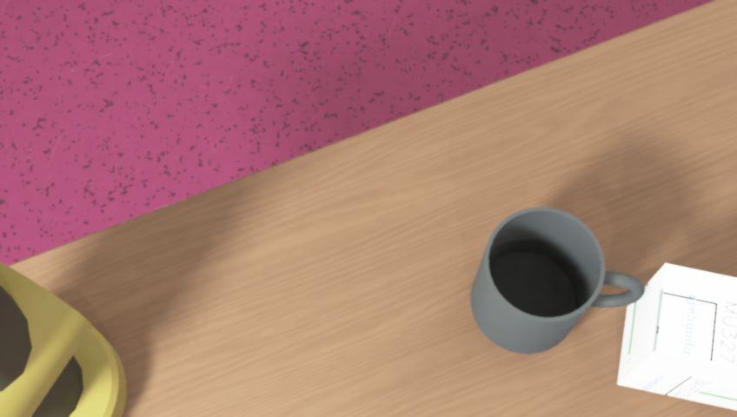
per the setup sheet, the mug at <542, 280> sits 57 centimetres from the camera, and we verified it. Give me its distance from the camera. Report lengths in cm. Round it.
The answer is 57 centimetres.

